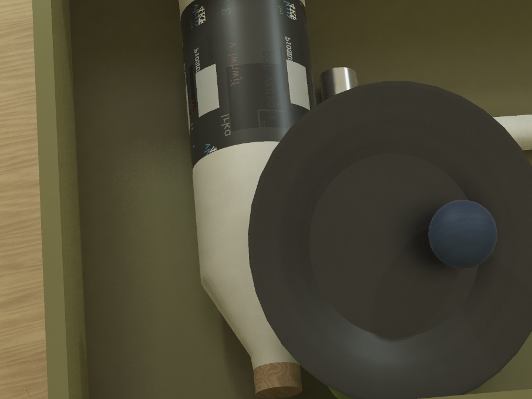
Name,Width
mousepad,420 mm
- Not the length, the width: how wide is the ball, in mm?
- 42 mm
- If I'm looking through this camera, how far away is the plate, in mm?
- 925 mm
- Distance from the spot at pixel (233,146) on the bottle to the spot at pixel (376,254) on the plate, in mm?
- 120 mm
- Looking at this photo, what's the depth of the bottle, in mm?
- 960 mm
